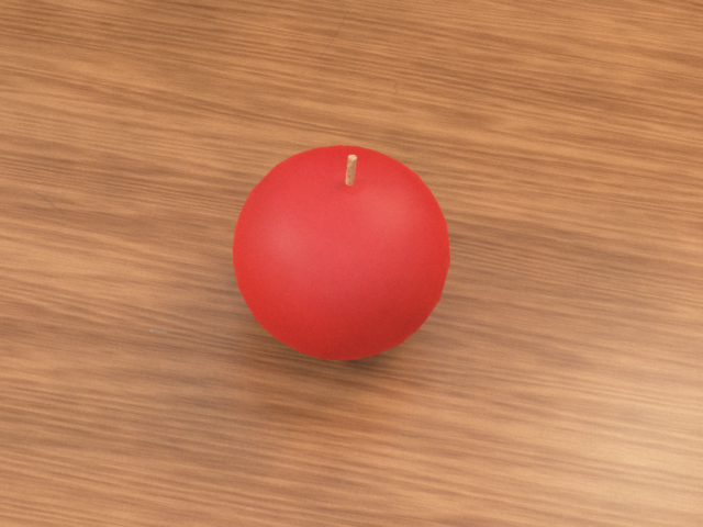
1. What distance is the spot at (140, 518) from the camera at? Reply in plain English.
The depth of the spot at (140, 518) is 252 millimetres.
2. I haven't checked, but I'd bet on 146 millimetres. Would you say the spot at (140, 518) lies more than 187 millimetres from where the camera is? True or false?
True.
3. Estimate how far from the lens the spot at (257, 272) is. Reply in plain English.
Measured from the camera, the spot at (257, 272) is 256 millimetres away.
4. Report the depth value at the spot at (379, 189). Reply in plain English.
The camera is separated from the spot at (379, 189) by 256 millimetres.
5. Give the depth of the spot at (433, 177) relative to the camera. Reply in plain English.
The z-distance from the camera to the spot at (433, 177) is 352 millimetres.
